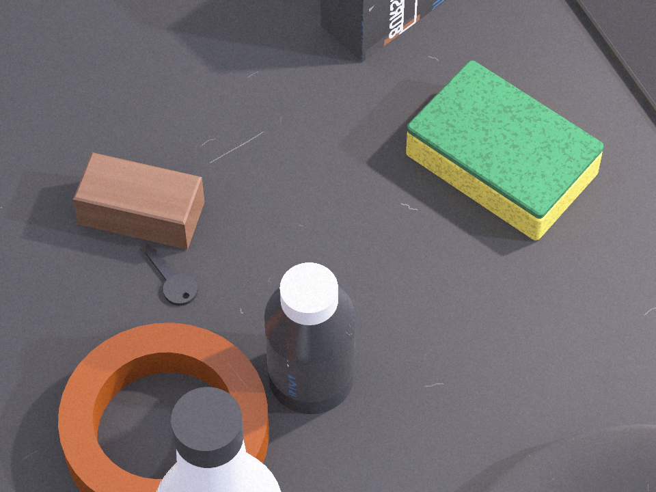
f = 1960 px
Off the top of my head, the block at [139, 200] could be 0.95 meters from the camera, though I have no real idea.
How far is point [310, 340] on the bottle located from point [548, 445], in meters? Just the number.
0.145

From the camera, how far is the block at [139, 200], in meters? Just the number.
1.122

